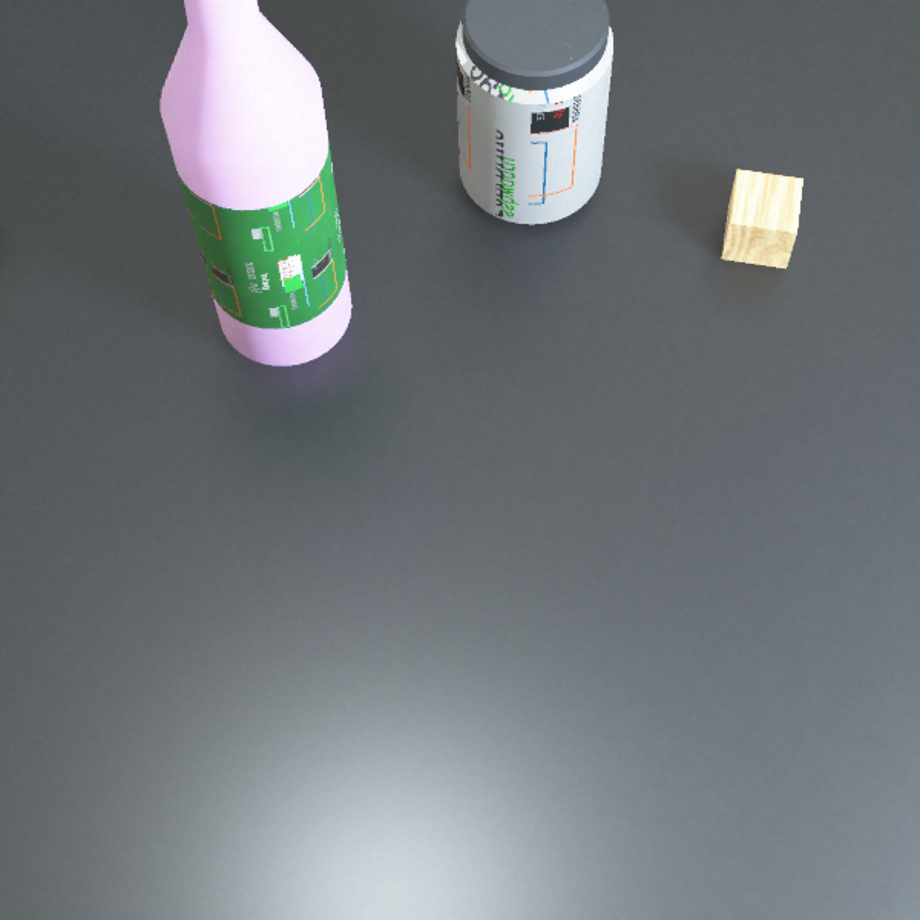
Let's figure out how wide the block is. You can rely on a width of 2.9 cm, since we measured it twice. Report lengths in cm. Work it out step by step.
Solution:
True size = 2.9 cm (given)
Answer: 2.9 cm
